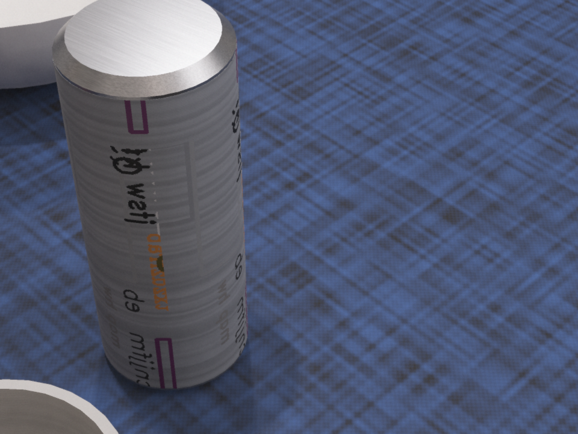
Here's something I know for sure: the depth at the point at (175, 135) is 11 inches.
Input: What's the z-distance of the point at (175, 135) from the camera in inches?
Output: 11
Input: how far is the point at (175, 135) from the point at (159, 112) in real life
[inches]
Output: 0.3
